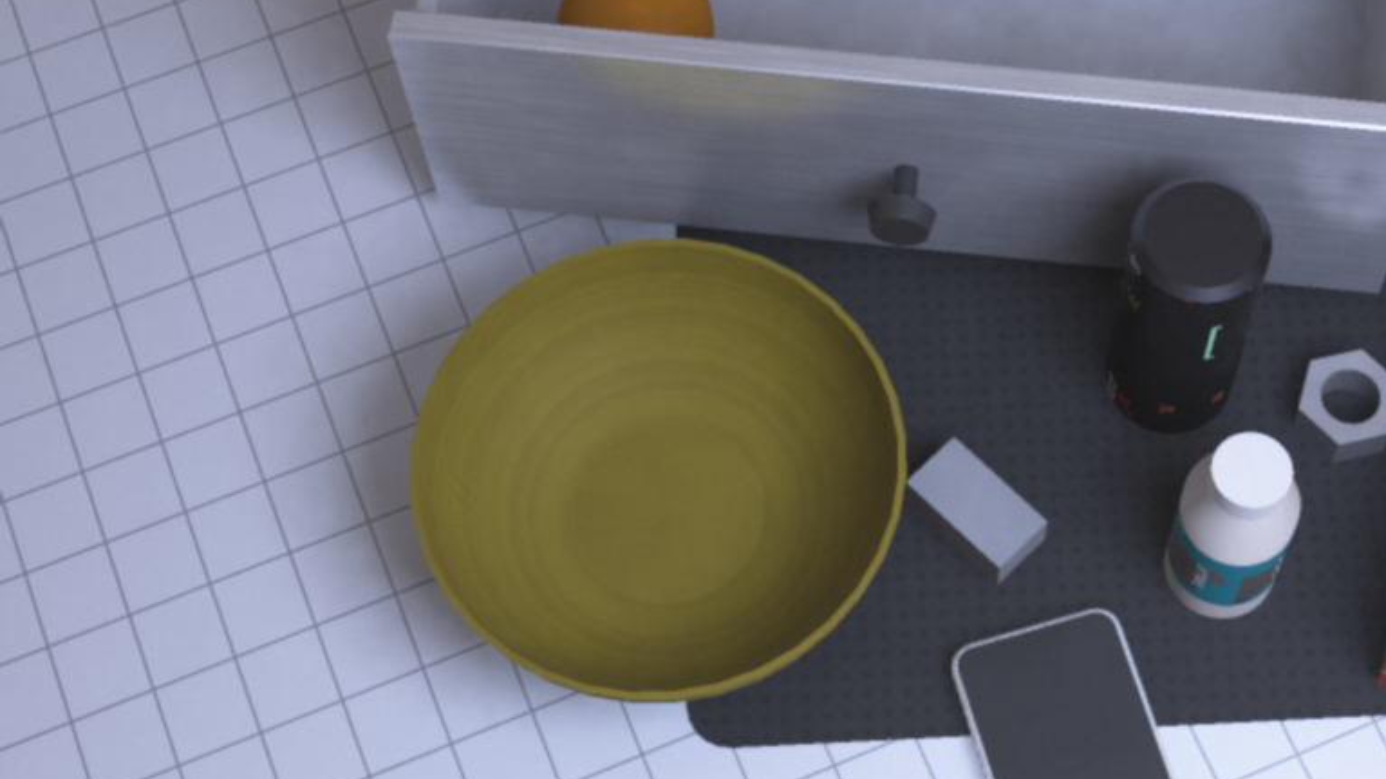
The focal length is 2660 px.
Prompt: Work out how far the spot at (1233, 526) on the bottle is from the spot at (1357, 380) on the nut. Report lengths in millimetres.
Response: 136

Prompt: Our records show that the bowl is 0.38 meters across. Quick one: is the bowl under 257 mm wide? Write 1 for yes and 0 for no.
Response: 0

